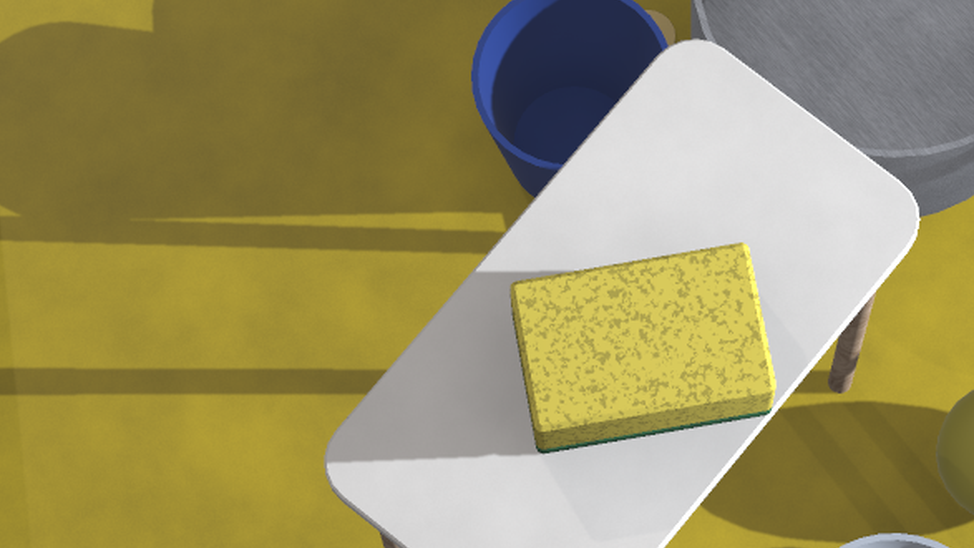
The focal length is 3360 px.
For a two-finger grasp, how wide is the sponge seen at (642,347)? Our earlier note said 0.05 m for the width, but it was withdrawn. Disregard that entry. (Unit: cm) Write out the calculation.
Distance: about 124.6 cm
Edge pixels: (629, 263), (658, 431)
Apparent size = sqrt((658 - 629)^2 + (431 - 263)^2) = 170 px
Physical size = distance * apparent size / focal length = 124.6 * 170 / 3360 = 6.3 cm
